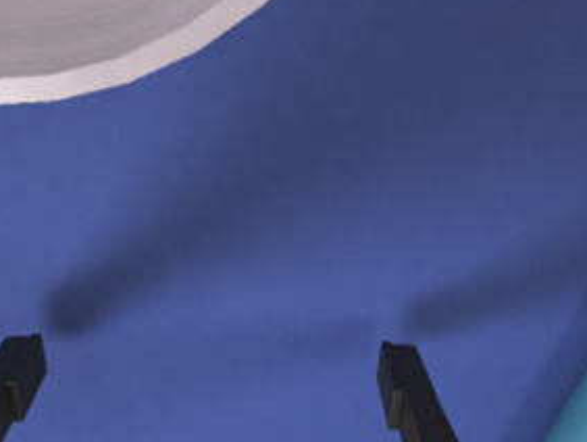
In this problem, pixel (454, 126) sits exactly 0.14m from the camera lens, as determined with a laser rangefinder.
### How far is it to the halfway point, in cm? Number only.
7

